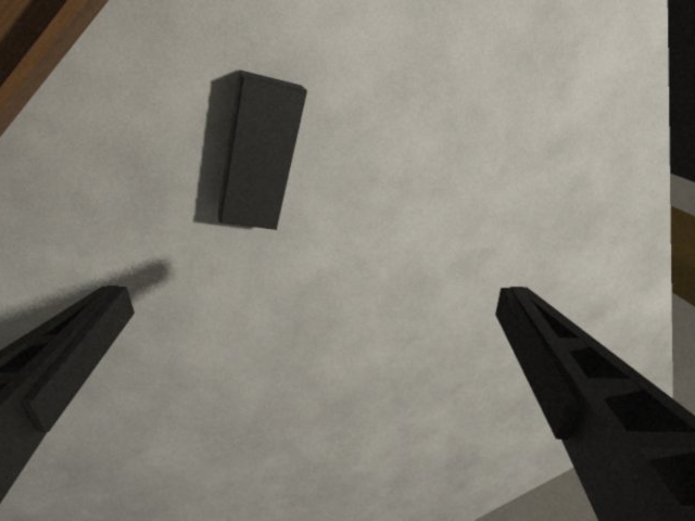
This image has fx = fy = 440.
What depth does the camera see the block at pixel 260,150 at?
187mm.
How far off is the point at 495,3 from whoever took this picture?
200mm.
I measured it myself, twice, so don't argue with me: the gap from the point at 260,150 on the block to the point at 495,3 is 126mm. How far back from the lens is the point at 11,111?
154mm.
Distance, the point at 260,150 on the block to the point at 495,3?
126mm.
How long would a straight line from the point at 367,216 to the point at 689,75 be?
595mm.
